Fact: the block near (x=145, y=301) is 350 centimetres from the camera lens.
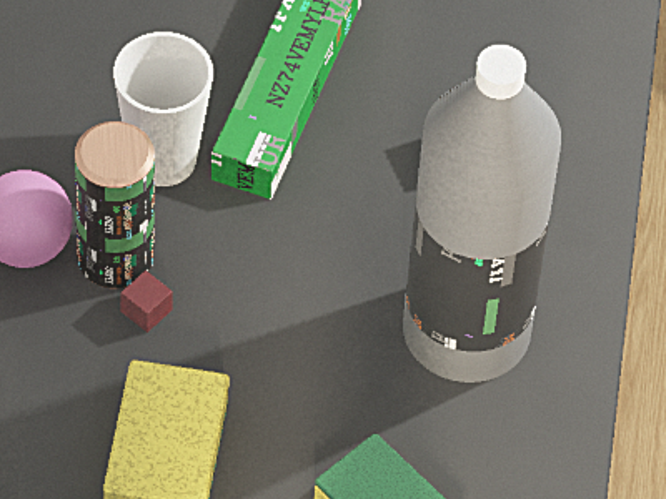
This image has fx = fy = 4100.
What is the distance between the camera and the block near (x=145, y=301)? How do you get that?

Distance ~ 350.0 cm (from the question)
So the depth is 350.0 cm.
